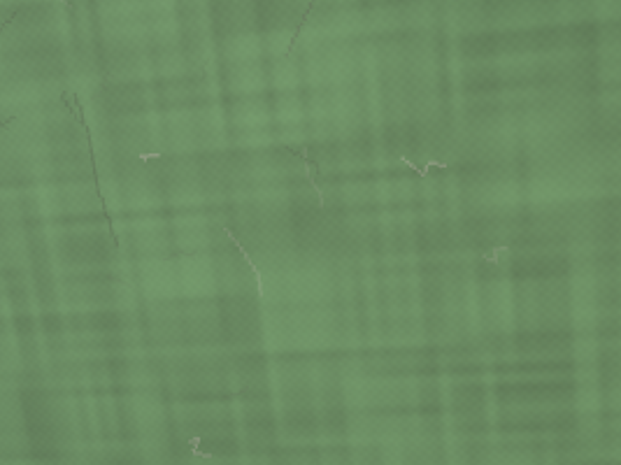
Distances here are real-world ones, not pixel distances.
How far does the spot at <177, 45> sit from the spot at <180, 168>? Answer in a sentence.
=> In the real scene, the spot at <180, 168> and the spot at <177, 45> are separated by 2.5 centimeters, point to point.
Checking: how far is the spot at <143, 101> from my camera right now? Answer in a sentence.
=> Along the camera's viewing axis, the spot at <143, 101> is 20 centimeters out.
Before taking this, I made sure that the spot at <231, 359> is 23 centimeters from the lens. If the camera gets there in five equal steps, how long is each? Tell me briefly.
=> It works out to 4.6 centimeters.
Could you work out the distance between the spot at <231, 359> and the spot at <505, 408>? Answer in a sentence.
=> The Euclidean distance from the spot at <231, 359> to the spot at <505, 408> measures 6 centimeters.
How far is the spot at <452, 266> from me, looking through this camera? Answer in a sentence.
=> The distance from the camera to the spot at <452, 266> is 21.7 centimeters.
